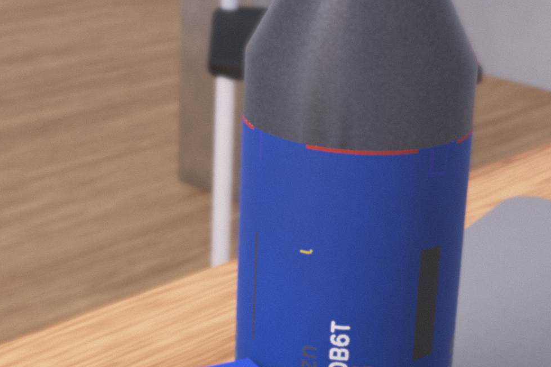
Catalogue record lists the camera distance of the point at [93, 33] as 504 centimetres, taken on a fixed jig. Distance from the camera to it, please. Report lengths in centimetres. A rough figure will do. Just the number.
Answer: 504
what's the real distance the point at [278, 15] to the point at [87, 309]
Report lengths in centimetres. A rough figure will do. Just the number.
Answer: 248
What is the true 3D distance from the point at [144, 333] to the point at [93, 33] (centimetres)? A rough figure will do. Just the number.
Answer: 456
